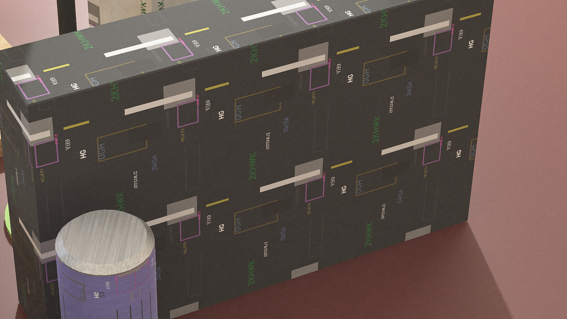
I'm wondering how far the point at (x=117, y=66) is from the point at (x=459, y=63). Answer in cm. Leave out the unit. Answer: 22.7
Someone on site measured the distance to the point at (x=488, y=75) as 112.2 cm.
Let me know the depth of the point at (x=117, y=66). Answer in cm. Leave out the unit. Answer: 81.5
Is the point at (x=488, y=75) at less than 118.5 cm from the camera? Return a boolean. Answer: true
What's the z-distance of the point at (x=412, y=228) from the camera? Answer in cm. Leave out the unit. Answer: 97.6
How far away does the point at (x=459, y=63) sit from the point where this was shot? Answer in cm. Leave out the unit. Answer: 91.3
